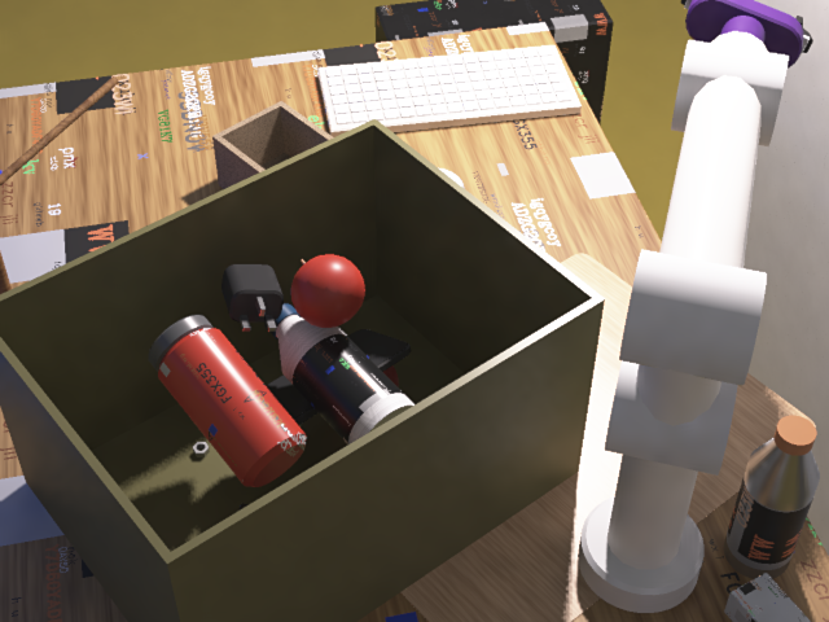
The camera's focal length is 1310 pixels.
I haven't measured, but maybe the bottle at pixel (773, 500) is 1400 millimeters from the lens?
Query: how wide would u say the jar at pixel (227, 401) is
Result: 61 millimeters
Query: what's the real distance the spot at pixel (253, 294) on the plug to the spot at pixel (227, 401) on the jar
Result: 104 millimeters
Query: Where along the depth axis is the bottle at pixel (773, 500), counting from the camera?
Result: 1040 millimeters
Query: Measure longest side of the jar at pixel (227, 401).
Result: 152 millimeters
